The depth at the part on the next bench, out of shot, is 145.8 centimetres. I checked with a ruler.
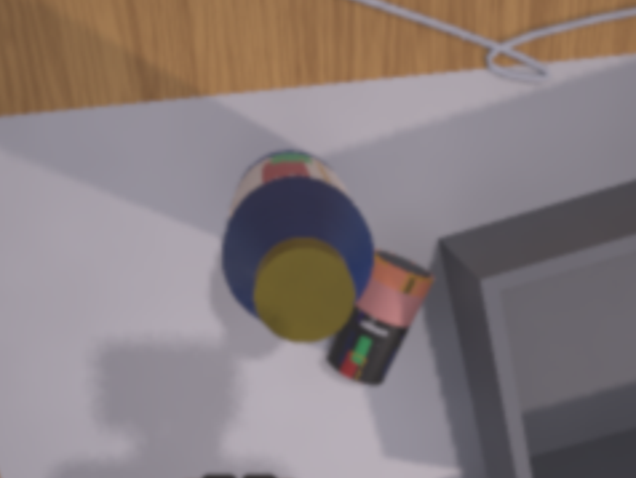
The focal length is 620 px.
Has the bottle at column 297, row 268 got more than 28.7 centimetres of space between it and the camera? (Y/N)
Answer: N
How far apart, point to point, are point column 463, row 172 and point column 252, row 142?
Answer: 10.4 centimetres
